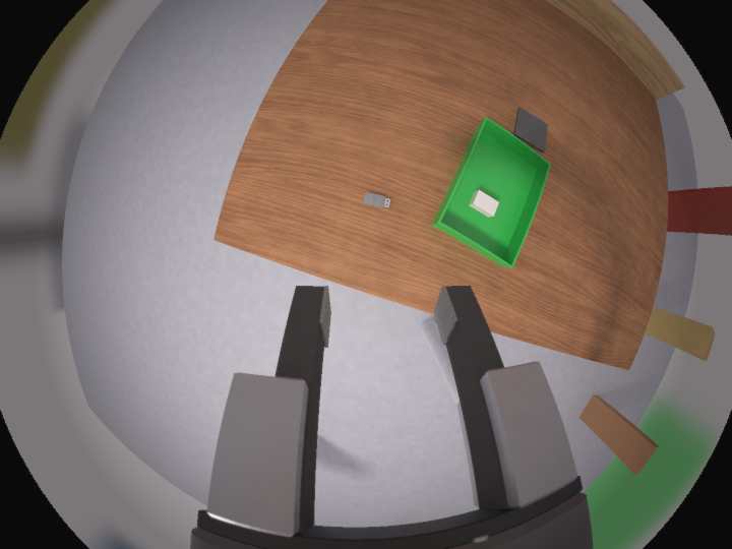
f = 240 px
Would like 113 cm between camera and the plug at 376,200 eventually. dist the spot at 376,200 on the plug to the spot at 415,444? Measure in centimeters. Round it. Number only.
178
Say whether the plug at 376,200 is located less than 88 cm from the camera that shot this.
yes
